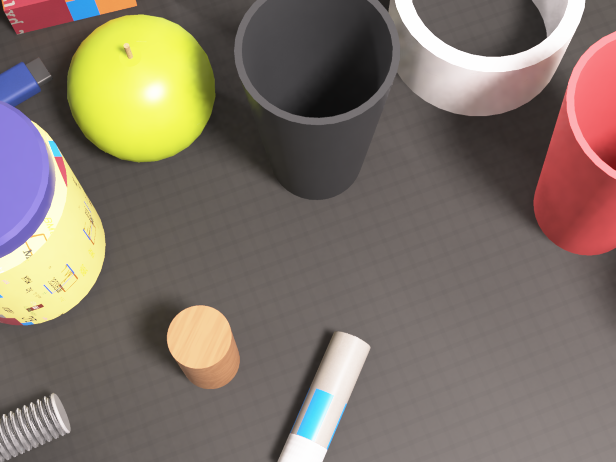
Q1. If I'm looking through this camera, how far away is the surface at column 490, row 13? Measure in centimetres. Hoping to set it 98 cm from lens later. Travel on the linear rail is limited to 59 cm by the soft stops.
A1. 53.2

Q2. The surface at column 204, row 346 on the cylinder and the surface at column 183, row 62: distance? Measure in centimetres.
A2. 13

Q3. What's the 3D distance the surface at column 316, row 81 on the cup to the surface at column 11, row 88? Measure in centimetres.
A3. 15.6

